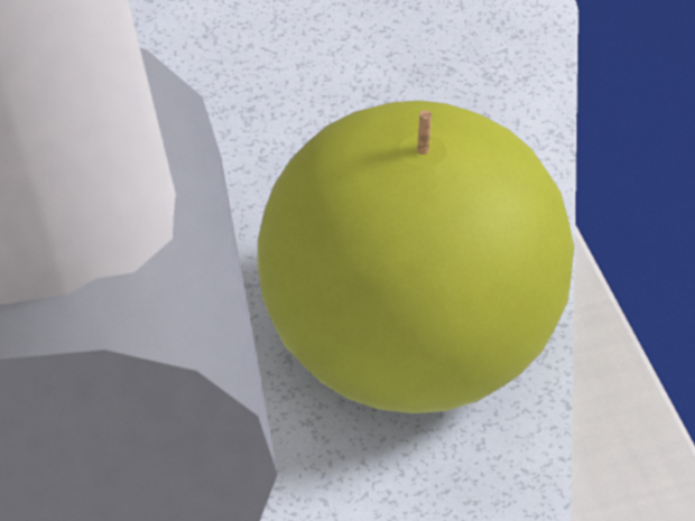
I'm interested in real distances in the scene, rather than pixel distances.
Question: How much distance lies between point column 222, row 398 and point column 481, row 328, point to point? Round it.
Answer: About 21 centimetres.

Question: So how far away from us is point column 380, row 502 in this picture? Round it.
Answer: About 53 centimetres.

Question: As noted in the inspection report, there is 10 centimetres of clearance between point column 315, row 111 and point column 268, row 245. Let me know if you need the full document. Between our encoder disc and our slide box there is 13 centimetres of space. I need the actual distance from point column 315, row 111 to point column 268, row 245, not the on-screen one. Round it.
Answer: 10 centimetres.

